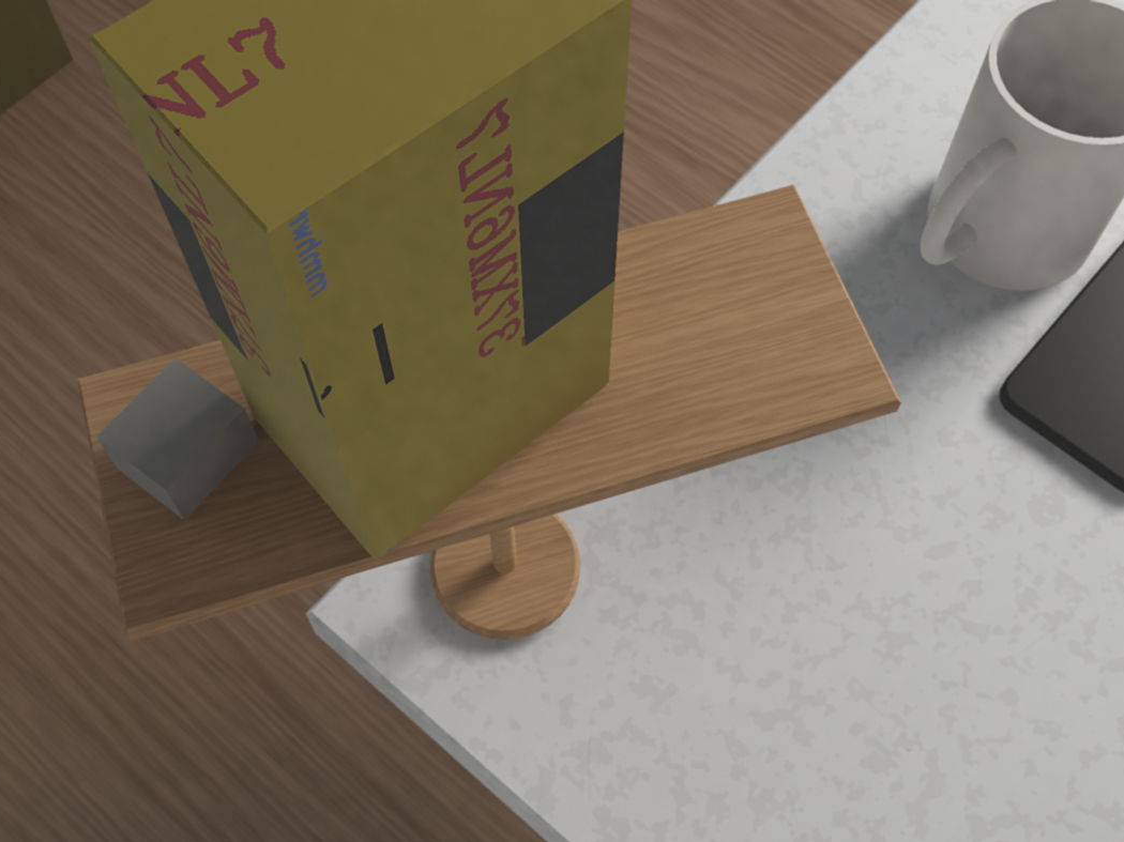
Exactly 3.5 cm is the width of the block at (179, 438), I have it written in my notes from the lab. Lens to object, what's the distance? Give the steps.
True size = 3.5 cm (your figure)
Opposite edges: (137, 397), (223, 479)
Size in pixels = √((223 - 137)² + (479 - 397)²) = 119 px
Focal length ≈ 1400 px
Depth = focal length · true size / size in pixels = 1400 · 3.5 / 119 = 41.2 cm
